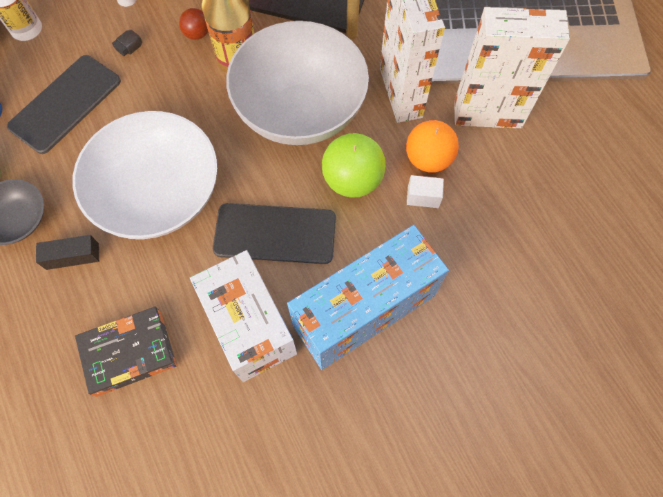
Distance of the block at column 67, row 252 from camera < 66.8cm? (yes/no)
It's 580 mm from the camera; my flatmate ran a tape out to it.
Yes
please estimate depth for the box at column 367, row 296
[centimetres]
50.2
